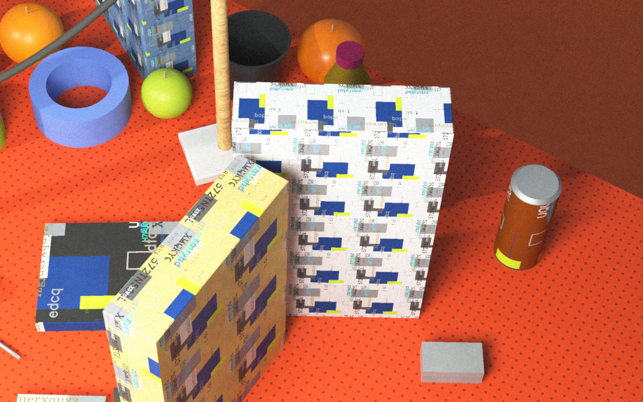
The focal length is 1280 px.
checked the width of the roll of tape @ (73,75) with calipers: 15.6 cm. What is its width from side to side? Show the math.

Real size = 15.6 cm (given)
Answer: 15.6 cm
